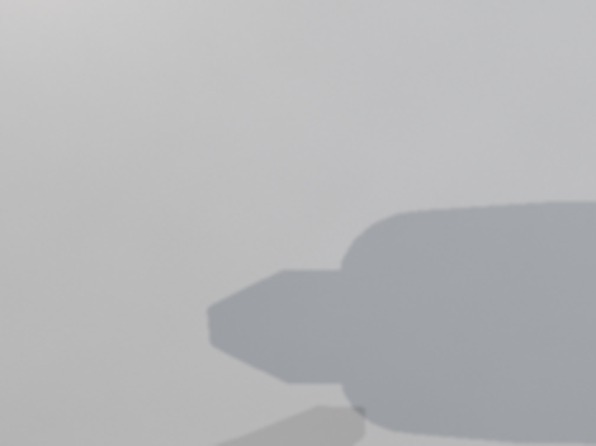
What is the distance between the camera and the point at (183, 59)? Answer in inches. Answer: Approximately 6.2 inches.
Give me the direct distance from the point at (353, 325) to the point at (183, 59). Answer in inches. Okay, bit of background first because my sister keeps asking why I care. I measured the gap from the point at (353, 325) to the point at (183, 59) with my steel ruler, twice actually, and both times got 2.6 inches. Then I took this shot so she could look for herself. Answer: 2.6 inches.
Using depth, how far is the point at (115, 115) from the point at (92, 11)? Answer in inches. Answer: Approximately 0.8 inches.
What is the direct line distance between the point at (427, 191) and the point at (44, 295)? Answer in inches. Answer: Approximately 3.2 inches.
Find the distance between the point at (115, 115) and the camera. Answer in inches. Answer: Approximately 6.6 inches.
